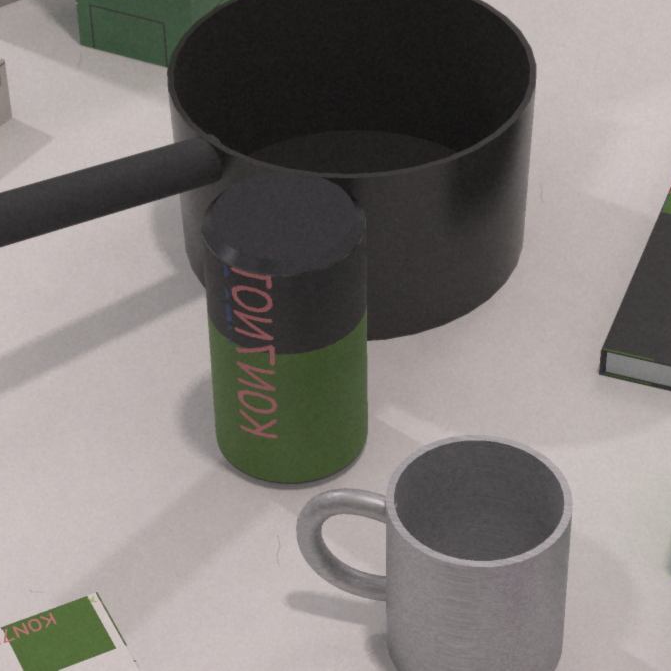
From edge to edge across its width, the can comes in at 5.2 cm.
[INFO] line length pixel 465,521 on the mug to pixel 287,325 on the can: 8.4 cm
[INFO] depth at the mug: 68.9 cm
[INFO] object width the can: 5.2 cm
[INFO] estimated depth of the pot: 89.3 cm
